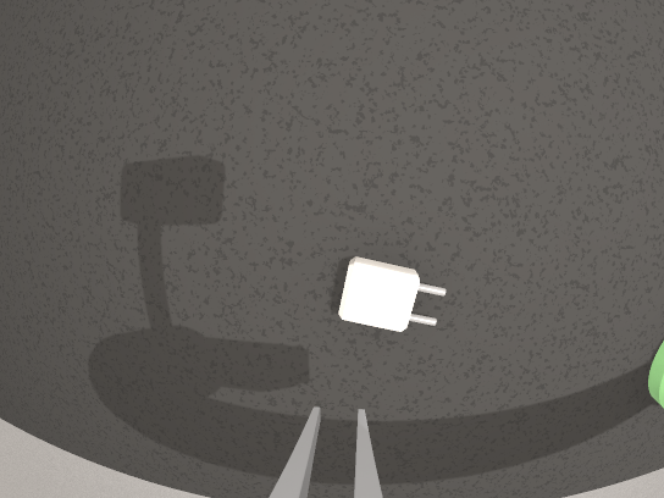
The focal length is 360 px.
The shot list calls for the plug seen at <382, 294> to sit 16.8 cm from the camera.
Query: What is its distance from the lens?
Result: 19.2 cm
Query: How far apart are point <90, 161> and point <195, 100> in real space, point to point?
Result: 9.4 cm
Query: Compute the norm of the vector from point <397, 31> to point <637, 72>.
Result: 15.9 cm
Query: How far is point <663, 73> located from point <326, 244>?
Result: 25.5 cm
